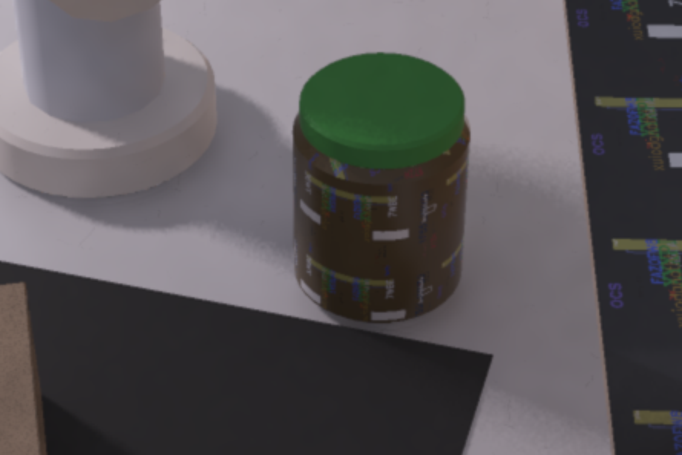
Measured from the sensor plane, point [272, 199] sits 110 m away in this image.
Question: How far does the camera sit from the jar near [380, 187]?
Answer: I'd estimate 92cm.

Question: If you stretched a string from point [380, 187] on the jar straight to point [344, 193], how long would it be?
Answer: Close to 2cm.

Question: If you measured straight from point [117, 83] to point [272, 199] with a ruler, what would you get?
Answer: About 10.9cm, straight-line.

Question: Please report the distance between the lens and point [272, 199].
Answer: 110 m can't be right. It looks like about 106.5cm.

